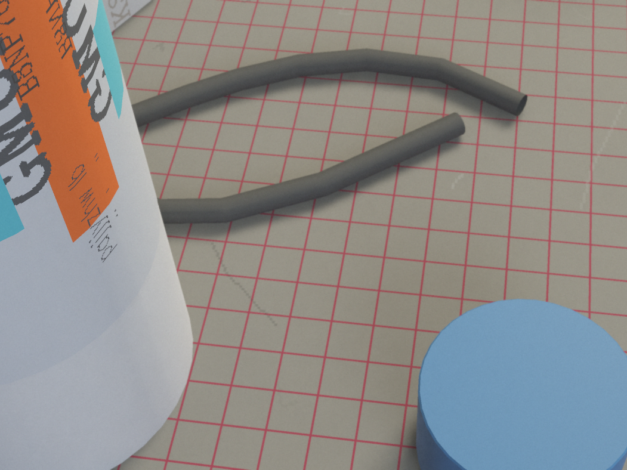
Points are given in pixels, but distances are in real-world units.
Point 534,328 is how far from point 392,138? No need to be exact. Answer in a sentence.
Taking depth into account, point 392,138 and point 534,328 are 8 cm apart.
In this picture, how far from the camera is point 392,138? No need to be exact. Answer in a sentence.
Point 392,138 has a depth from the camera of 26 cm.
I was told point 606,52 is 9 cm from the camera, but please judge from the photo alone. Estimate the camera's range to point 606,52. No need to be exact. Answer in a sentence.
The depth of point 606,52 is 27 cm.
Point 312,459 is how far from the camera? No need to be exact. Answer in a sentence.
The depth of point 312,459 is 21 cm.
